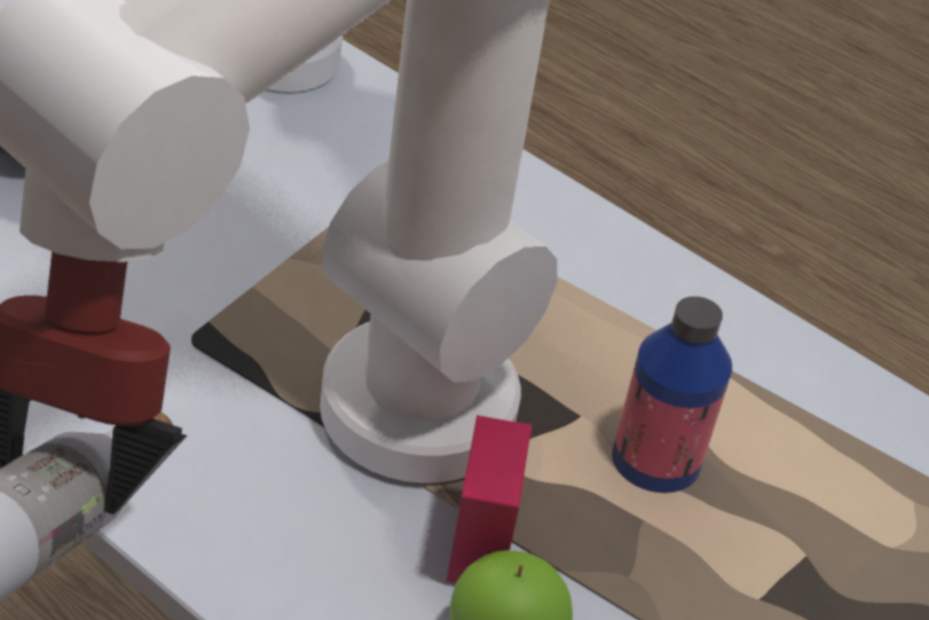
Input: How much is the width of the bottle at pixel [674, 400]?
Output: 60 mm.
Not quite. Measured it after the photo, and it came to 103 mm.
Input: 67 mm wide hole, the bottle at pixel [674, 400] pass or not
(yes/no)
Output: No.
